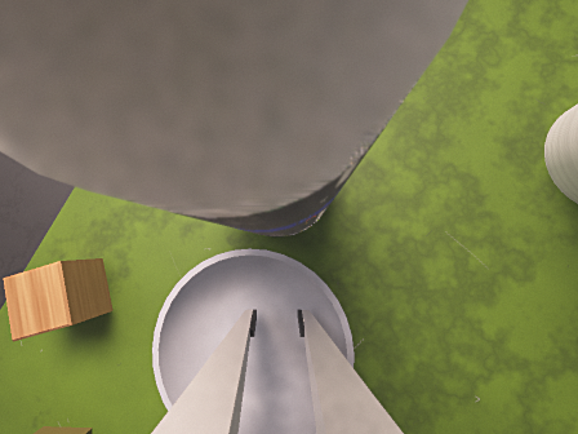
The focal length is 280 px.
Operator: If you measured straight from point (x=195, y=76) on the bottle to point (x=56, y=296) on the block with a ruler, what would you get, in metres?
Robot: 0.163 meters
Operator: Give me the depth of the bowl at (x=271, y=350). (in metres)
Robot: 0.149 meters
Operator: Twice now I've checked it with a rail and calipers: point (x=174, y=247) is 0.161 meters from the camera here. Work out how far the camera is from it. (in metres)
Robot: 0.161 meters
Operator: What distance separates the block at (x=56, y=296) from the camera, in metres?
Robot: 0.129 meters
